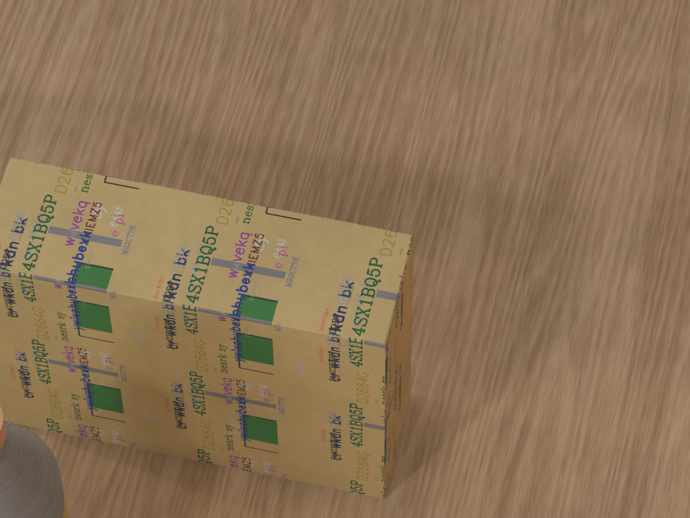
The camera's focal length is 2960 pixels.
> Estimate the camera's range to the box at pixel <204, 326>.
1.4 metres
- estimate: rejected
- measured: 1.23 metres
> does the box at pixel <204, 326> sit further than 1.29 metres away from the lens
no
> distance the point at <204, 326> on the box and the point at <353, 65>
0.26 metres
